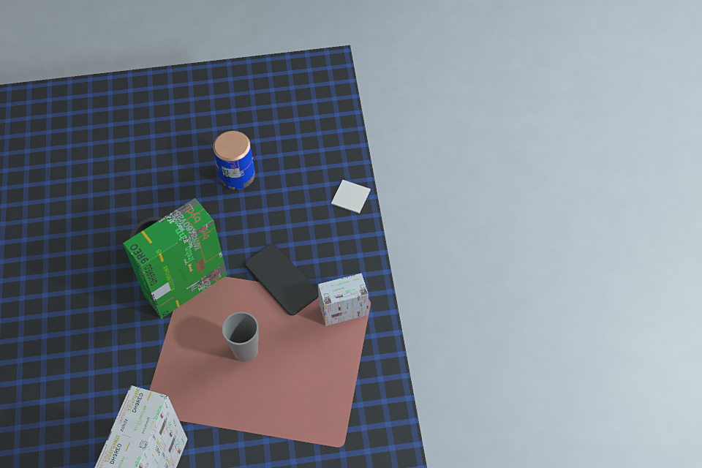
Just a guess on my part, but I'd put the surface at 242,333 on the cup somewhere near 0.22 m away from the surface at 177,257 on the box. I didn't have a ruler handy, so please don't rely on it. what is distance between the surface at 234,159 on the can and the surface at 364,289 About 0.38 m.
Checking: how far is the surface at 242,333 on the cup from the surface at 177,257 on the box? 0.19 m
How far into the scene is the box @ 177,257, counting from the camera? It's about 1.78 m away.
